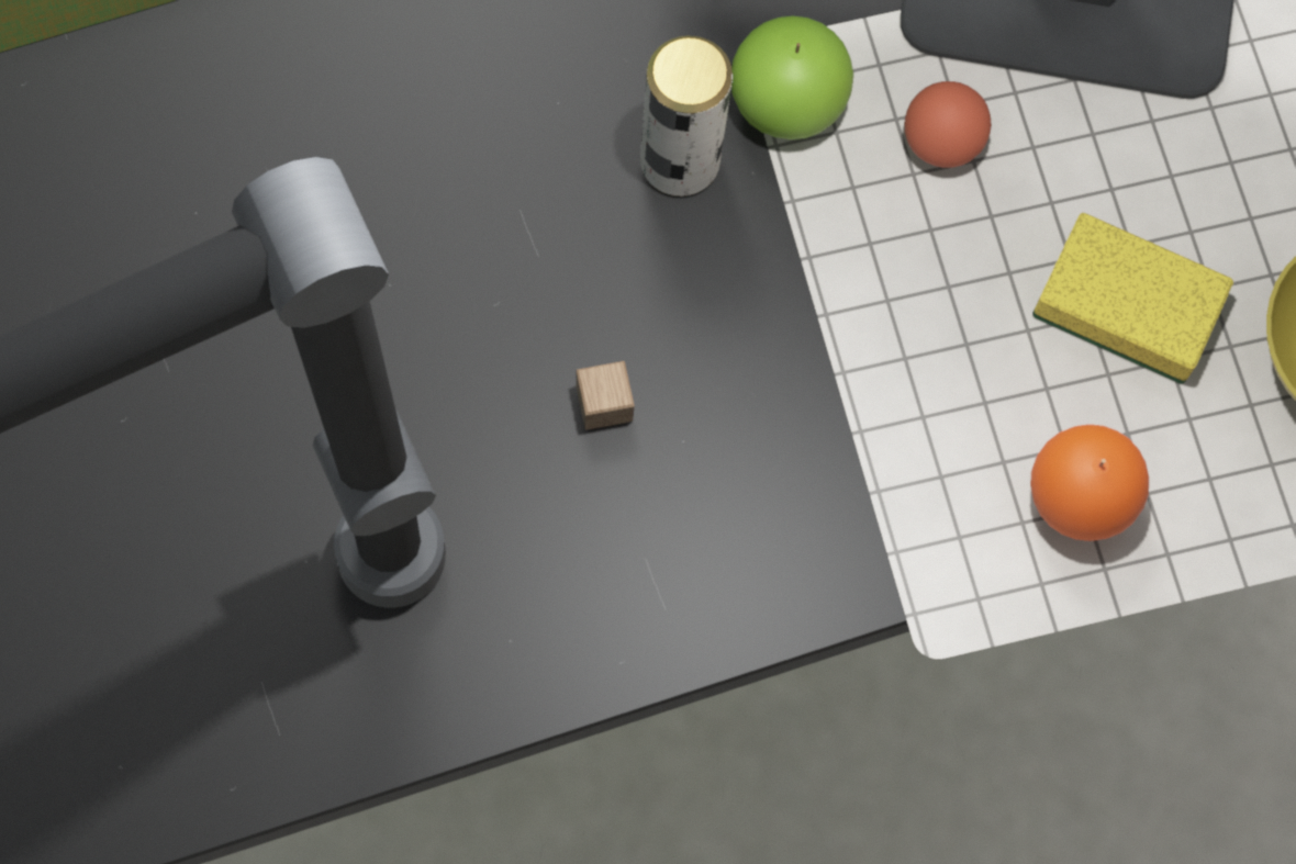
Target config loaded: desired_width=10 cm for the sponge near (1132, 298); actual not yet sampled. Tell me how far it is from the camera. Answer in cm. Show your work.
Actual size: about 10.7 cm
Edges: (1056, 263), (1211, 333)
Apparent size = sqrt((1211 - 1056)^2 + (333 - 263)^2) = 170 px
Focal length: about 2610 px
Depth = focal length * actual size / apparent size = 2610 * 10.7 / 170 = 164.3 cm
